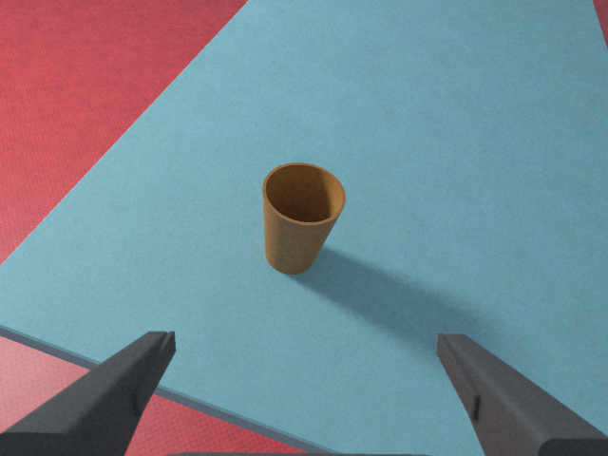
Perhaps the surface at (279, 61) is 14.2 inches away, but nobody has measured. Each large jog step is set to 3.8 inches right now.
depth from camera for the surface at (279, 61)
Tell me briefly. Along the camera's viewing axis, the surface at (279, 61) is 27.6 inches out.
